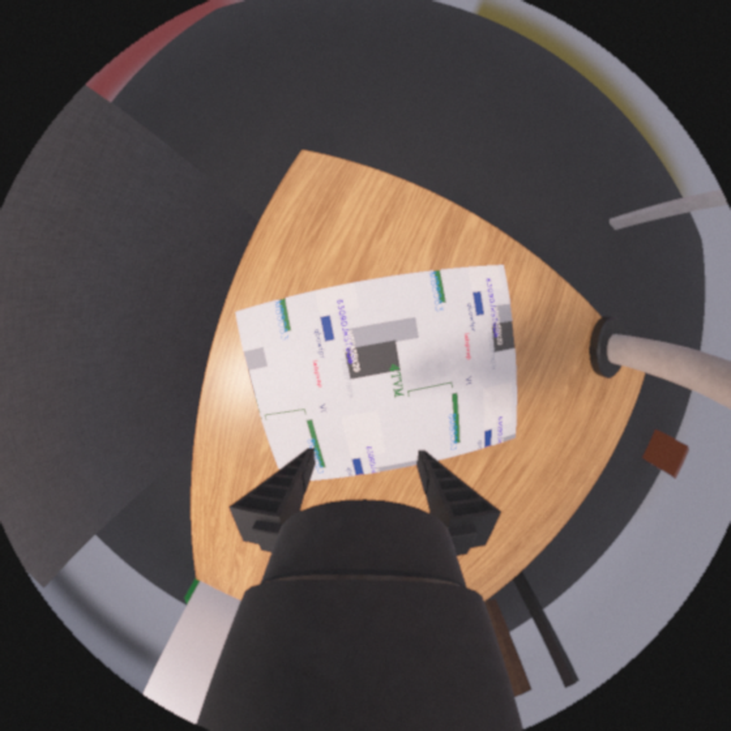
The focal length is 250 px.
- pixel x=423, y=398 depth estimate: 254 mm
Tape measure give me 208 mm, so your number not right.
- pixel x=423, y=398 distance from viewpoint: 208 mm
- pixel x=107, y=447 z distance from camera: 264 mm
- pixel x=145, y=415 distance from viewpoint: 379 mm
